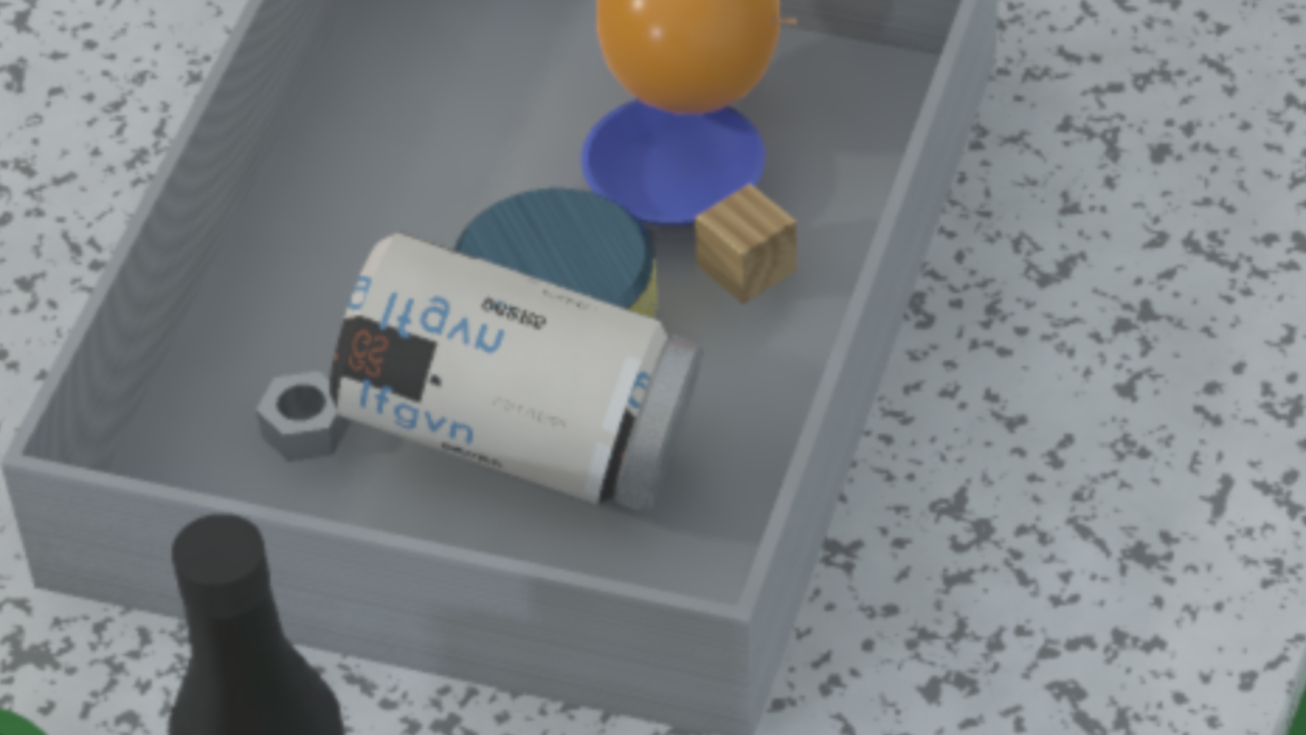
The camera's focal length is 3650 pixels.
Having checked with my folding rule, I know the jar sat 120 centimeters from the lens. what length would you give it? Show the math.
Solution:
Distance from the camera ≈ 120.0 cm (given)
Edge pixels: (348, 316), (681, 431)
Span in pixels = sqrt((681 - 348)^2 + (431 - 316)^2) = 352 px
True span = distance from the camera * span in pixels / focal length = 120.0 * 352 / 3650 = 11.6 cm
